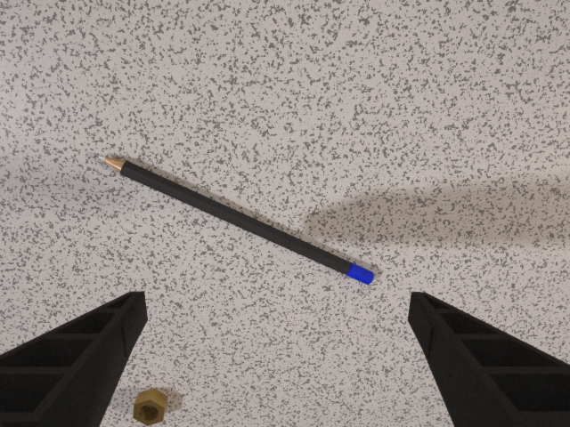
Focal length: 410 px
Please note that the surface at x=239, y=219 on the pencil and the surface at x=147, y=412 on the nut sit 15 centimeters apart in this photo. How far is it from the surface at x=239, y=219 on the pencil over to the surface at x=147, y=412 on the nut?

15 centimeters

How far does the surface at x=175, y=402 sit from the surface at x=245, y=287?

about 9.8 centimeters

